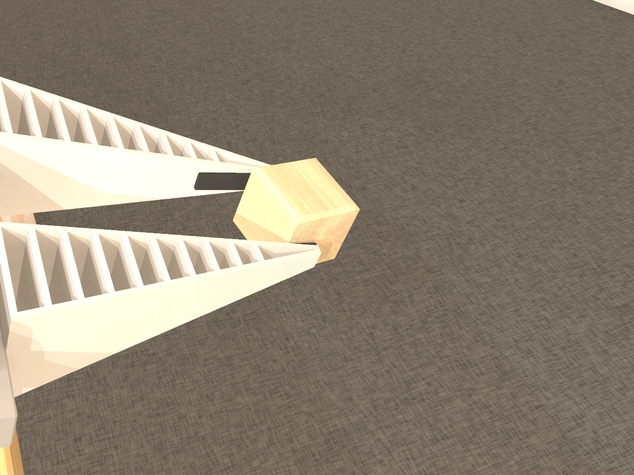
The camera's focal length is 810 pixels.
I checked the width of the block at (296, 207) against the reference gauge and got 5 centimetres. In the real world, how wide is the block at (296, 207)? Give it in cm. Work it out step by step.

True size = 5.0 cm (your figure)
No estimate is needed, so the answer is 5.0 cm.
